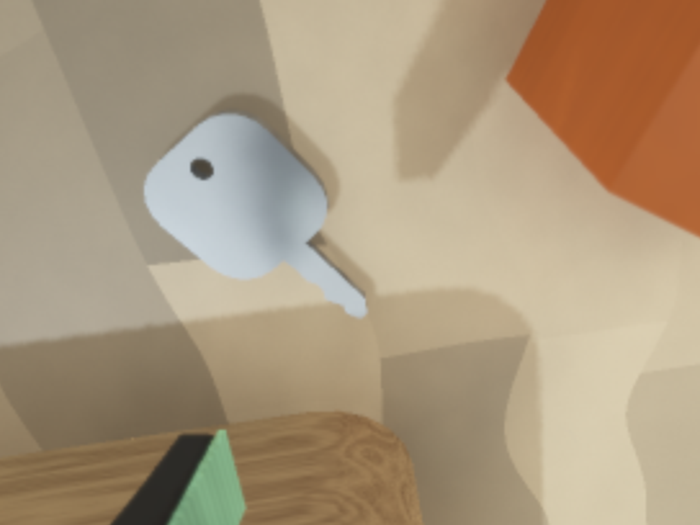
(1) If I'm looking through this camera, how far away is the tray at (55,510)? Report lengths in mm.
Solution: 137 millimeters
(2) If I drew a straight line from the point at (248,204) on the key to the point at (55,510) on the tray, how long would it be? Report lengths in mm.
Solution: 73 millimeters
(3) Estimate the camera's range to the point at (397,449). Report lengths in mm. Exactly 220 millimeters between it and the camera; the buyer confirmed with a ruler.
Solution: 220 millimeters
